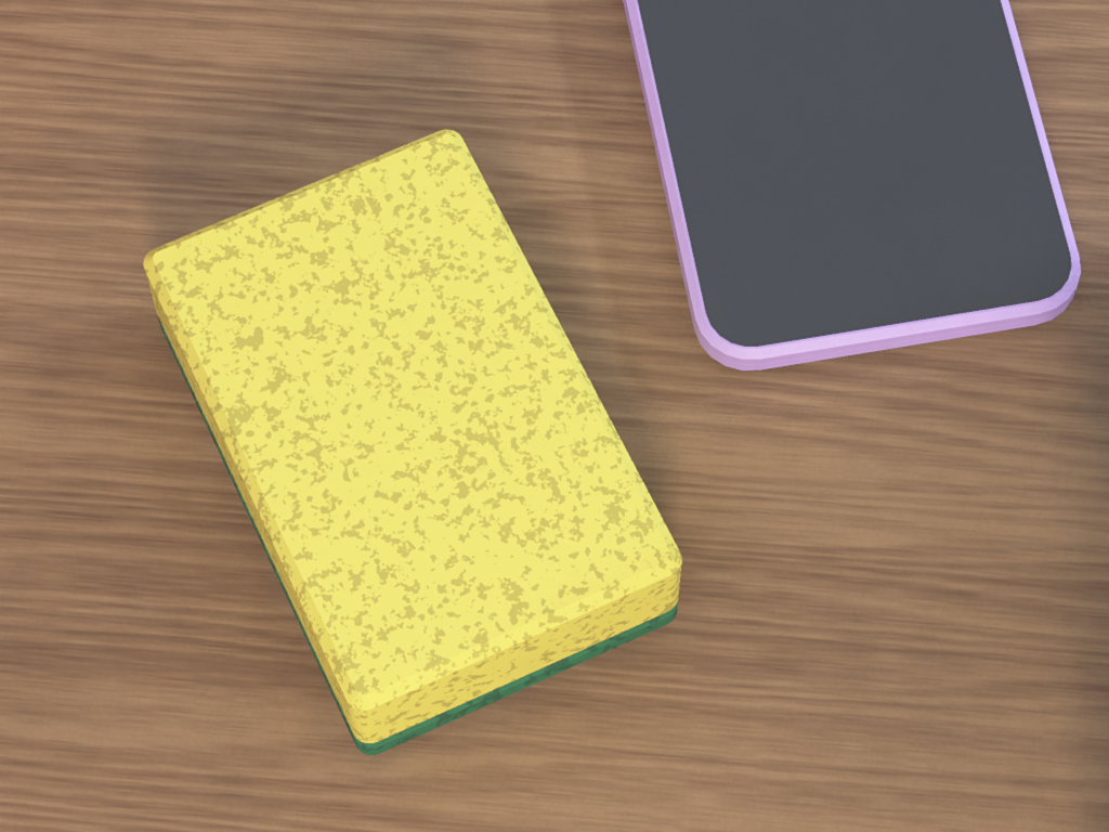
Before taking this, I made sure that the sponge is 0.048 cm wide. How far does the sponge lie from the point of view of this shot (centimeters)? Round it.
I'd say 56 cm.
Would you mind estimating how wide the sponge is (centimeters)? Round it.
It looks closer to 7 cm, so I'd double-check that 0.048 cm.
